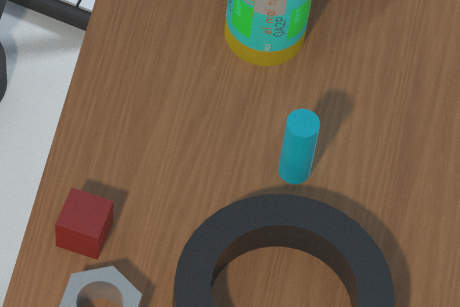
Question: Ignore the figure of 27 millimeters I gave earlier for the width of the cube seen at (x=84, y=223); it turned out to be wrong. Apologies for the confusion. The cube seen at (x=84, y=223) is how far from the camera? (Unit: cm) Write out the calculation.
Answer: Physical span ~ 2.9 cm
Edges: (59, 215), (109, 231)
Apparent span = sqrt((109 - 59)**2 + (231 - 215)**2) = 52 px
Focal length ~ 1800 px
Depth = focal length * physical span / apparent span = 1800 * 2.9 / 52 = 100.4 cm
